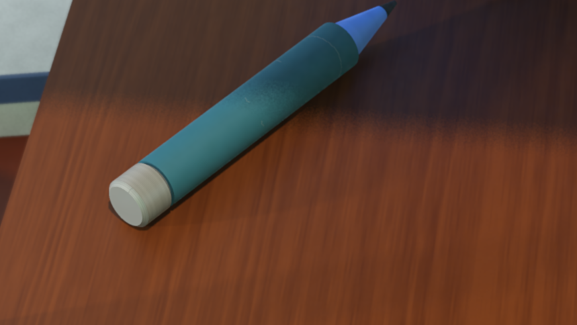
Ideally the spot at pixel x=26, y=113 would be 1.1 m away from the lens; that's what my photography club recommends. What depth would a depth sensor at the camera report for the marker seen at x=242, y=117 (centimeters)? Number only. 55
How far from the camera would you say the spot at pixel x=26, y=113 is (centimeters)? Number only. 86.6
